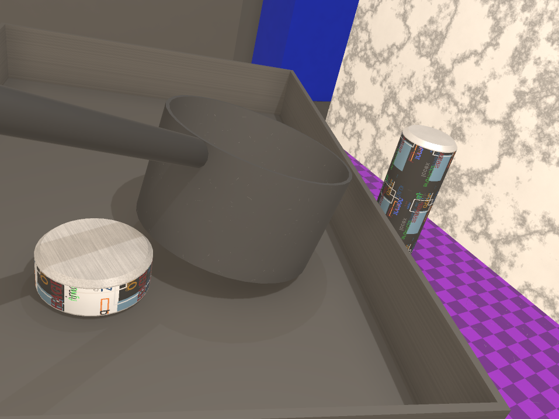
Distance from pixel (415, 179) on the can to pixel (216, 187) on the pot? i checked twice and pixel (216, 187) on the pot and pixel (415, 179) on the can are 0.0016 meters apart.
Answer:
0.0016 meters can't be right. It looks like about 0.201 meters.
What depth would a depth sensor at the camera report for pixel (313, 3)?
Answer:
approx. 2.516 meters
